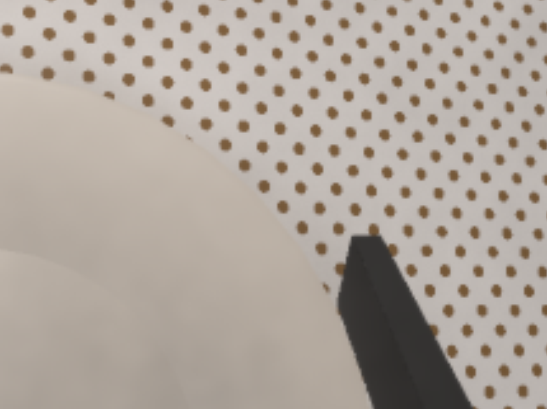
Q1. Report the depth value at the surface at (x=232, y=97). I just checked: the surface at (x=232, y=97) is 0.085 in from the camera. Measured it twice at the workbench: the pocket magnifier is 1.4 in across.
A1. About 10.9 in, going by the photo. Is 0.085 in a typo?

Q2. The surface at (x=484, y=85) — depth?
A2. 12.8 in.

